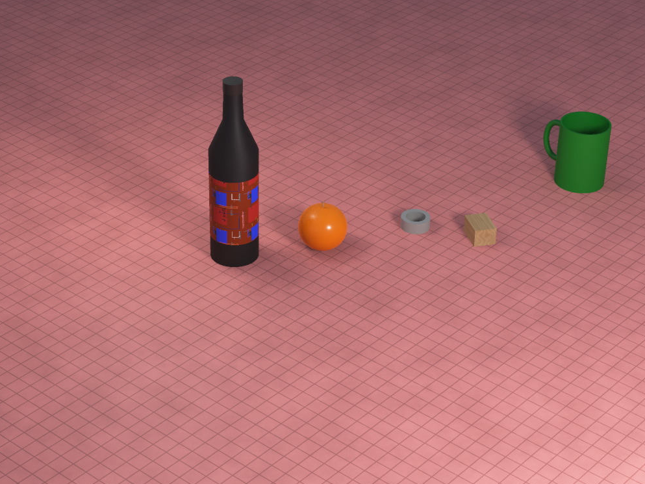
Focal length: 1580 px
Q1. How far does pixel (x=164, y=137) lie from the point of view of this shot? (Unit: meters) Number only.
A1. 2.8

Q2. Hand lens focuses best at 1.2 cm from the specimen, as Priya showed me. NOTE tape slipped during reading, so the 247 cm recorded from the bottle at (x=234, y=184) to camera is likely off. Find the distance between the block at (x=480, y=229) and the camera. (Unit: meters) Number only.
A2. 2.5

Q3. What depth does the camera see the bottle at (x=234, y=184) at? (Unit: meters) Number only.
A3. 2.37

